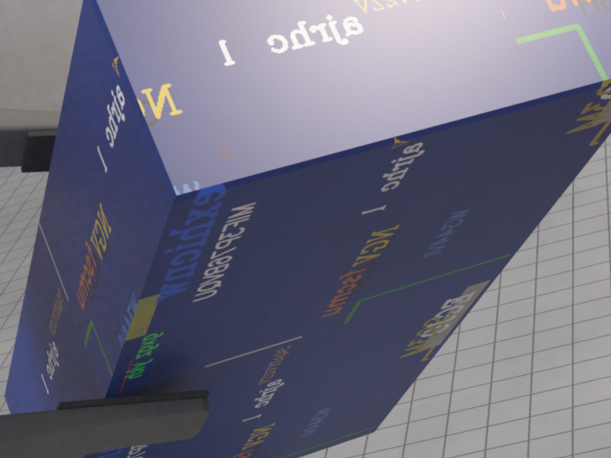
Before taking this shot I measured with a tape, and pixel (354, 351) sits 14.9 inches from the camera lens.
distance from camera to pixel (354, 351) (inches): 14.9
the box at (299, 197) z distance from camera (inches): 11
